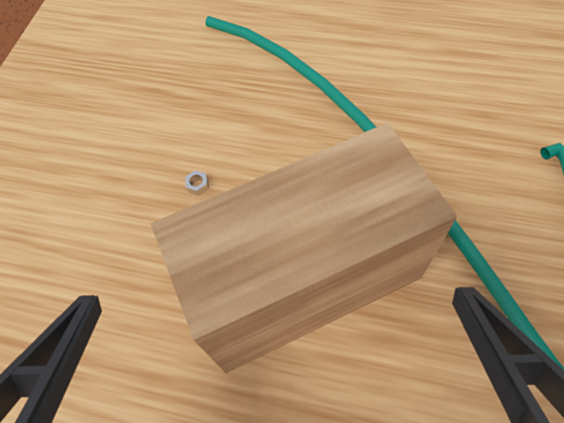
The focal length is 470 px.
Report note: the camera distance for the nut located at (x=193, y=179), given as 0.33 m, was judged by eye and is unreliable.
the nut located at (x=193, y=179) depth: 0.219 m
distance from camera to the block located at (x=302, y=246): 0.143 m
